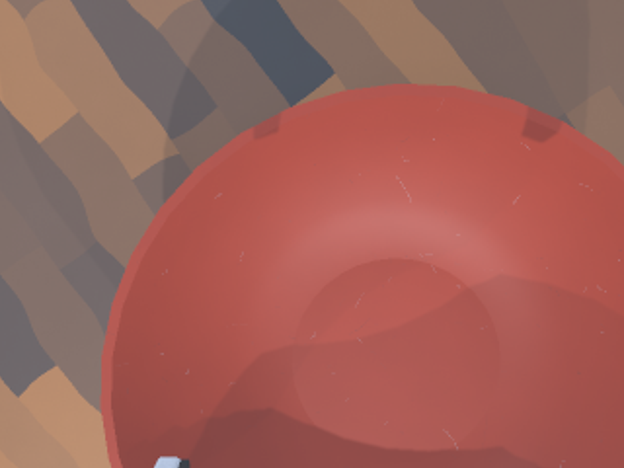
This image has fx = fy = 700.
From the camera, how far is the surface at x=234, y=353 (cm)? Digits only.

23.1

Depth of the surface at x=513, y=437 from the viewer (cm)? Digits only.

23.2

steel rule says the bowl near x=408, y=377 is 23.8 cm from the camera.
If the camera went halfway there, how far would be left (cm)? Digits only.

11.9

